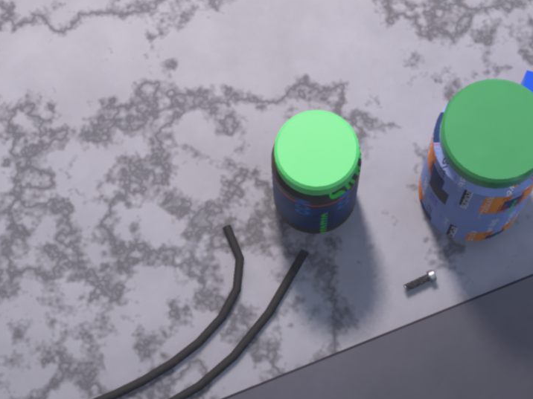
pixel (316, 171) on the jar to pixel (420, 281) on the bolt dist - 133 millimetres
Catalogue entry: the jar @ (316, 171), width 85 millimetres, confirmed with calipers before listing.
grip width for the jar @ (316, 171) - 85 millimetres
